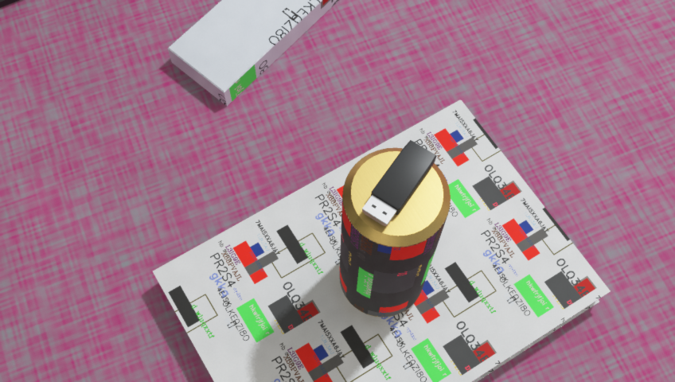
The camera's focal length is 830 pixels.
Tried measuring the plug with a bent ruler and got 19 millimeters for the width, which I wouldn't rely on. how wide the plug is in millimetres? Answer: 16 millimeters
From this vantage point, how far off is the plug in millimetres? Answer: 399 millimeters
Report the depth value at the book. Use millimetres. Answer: 520 millimeters
